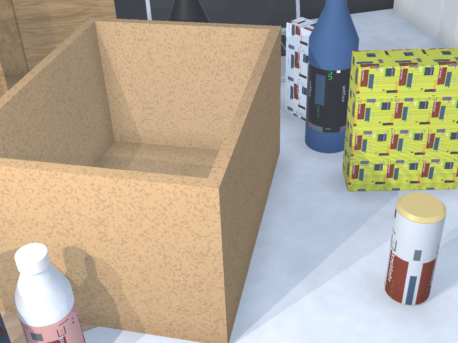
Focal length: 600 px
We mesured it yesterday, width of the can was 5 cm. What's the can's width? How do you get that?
True span ≈ 5.0 cm (your figure)
No estimate is needed, so the answer is 5.0 cm.
